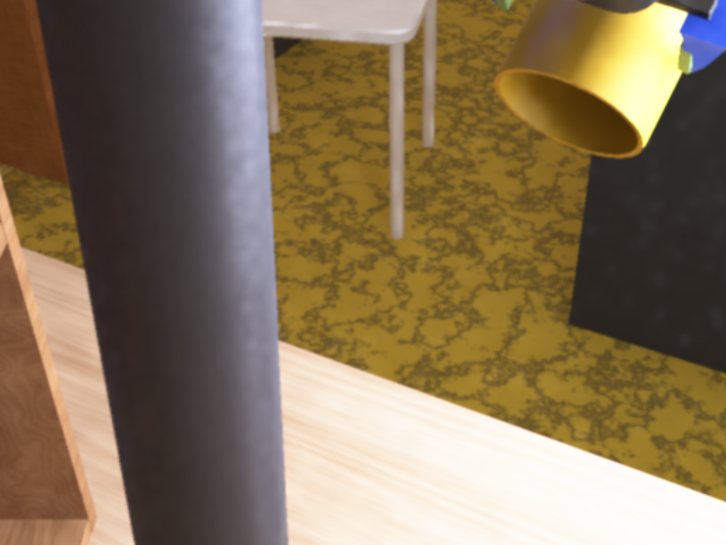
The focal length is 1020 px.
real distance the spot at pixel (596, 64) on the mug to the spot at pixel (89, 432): 19.7 inches
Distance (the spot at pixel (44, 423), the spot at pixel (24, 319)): 3.5 inches
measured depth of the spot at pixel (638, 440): 64.9 inches
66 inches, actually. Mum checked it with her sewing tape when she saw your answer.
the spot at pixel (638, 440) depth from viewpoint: 66 inches
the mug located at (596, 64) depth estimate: 20.2 inches
